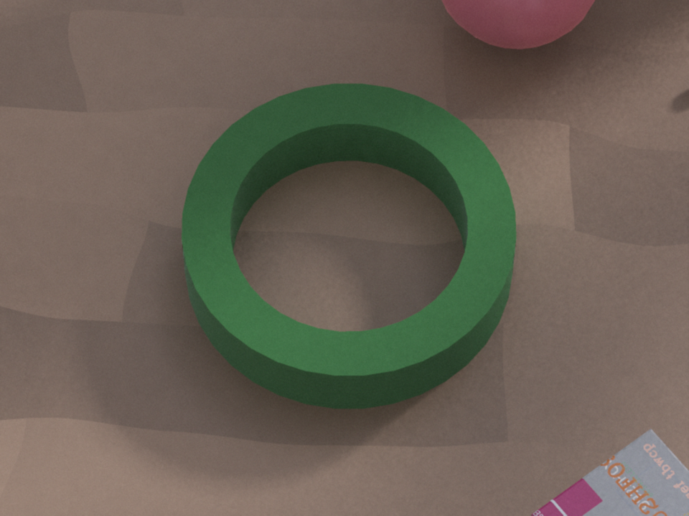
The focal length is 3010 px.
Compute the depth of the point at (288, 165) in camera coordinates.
roughly 98.9 centimeters

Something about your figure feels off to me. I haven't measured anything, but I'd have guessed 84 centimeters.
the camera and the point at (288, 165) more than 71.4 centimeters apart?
yes

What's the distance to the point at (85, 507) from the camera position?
roughly 93.8 centimeters

